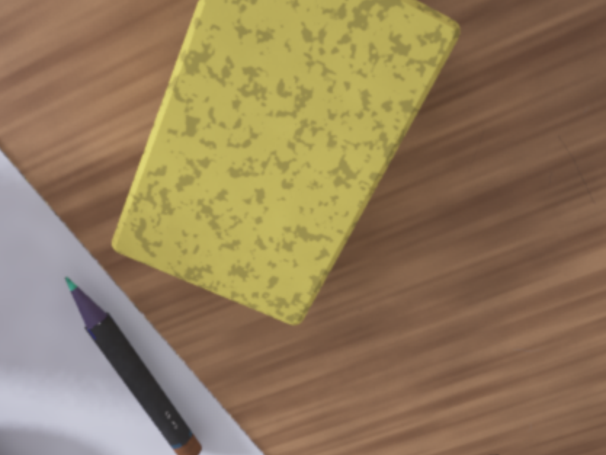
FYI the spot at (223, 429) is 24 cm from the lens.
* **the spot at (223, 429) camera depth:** 24 cm.
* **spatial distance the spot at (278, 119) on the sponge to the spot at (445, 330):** 11.5 cm.
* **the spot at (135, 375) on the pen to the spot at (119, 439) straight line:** 4.5 cm.
